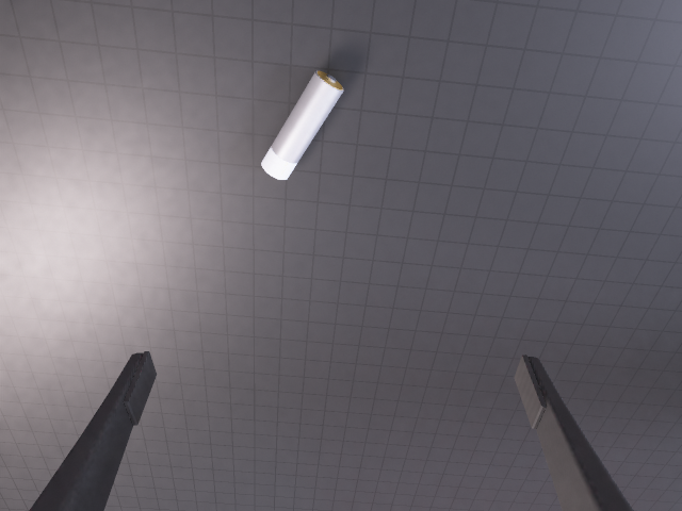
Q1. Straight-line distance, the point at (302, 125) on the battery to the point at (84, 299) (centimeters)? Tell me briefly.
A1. ~17.6 centimeters

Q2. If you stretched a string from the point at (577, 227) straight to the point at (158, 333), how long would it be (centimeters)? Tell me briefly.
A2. Roughly 25 centimeters in a straight line.

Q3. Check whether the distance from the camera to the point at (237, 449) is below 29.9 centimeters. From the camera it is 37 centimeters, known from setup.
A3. nope

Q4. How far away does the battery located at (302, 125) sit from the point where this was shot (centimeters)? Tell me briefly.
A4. 21.2 centimeters.

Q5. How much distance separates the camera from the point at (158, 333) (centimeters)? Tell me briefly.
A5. 30.3 centimeters from the camera.

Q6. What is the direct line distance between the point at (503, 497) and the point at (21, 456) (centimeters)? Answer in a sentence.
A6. I get 38.4 centimeters.

